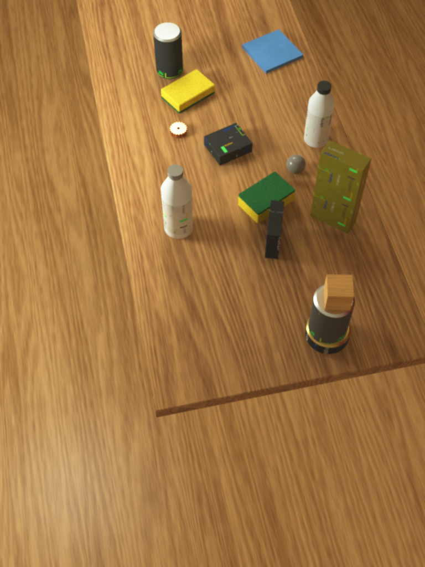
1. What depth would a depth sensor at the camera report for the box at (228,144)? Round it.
178 cm
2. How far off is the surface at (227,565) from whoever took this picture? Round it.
217 cm
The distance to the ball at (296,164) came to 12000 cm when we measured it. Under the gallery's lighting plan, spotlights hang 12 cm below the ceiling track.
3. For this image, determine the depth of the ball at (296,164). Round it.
About 174 cm, going by the photo. Is 12000 cm a typo?
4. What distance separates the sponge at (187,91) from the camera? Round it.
187 cm
